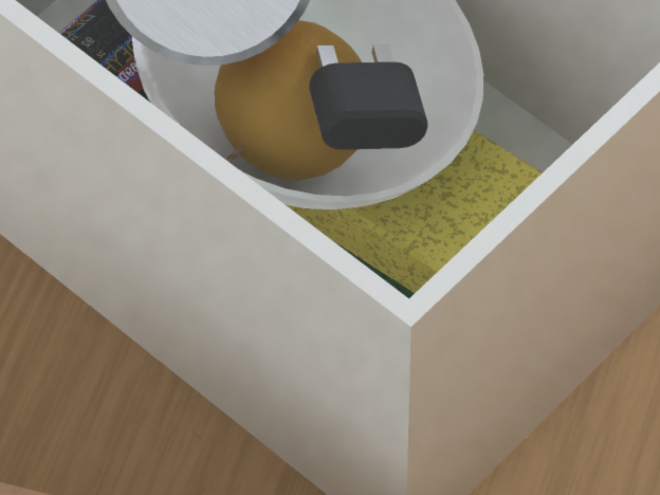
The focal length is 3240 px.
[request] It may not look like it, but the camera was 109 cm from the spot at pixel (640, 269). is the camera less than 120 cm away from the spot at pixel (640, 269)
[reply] Yes
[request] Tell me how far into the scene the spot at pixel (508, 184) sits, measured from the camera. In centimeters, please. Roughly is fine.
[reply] 112
